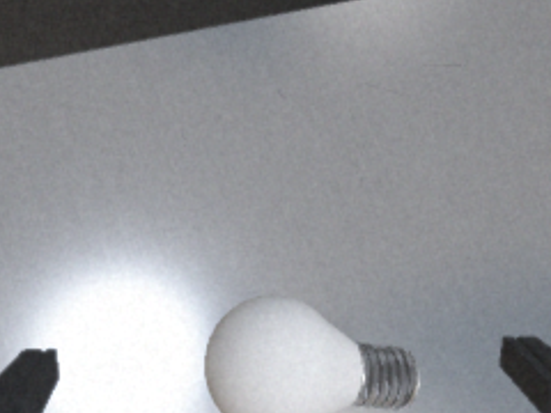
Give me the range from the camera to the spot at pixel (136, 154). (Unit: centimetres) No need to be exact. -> 25
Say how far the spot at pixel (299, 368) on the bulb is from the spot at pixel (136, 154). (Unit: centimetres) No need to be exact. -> 12
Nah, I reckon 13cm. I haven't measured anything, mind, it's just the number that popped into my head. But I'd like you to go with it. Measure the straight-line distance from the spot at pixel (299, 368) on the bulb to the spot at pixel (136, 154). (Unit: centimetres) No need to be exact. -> 12
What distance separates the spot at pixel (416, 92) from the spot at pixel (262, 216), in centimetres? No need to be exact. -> 12
